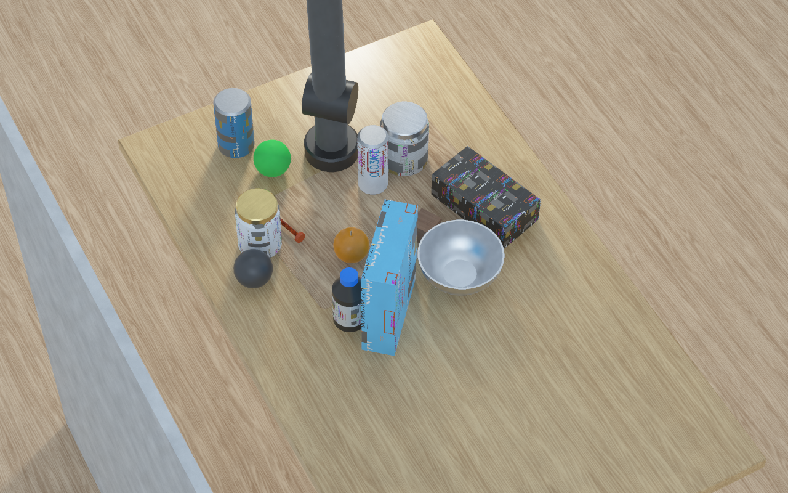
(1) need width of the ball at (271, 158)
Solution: 0.07 m
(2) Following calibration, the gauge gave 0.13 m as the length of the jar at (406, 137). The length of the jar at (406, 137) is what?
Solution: 0.13 m
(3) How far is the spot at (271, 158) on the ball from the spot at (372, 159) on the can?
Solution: 0.18 m
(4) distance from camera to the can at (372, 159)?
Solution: 3.01 m
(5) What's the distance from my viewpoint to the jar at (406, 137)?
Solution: 3.03 m
